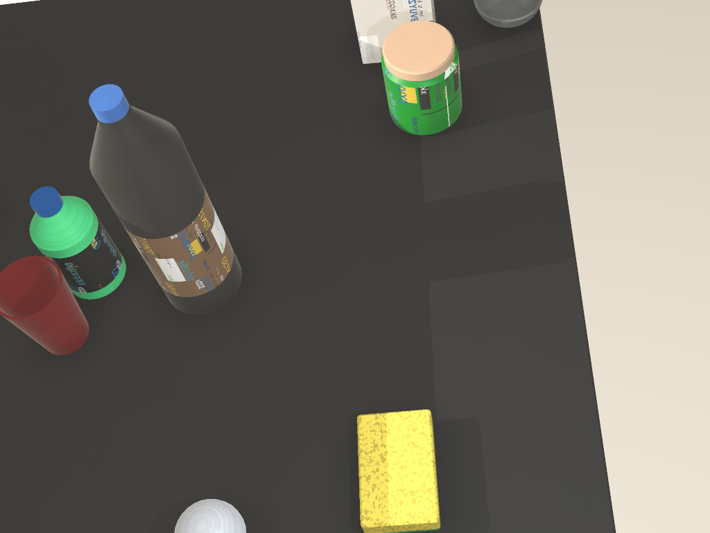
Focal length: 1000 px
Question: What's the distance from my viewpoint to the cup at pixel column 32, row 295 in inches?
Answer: I'd say 42.4 inches.

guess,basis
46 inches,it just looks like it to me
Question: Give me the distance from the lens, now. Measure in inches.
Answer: Roughly 42.4 inches from the viewpoint.

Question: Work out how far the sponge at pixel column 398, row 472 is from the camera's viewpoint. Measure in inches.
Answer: Looks like 37.1 inches.

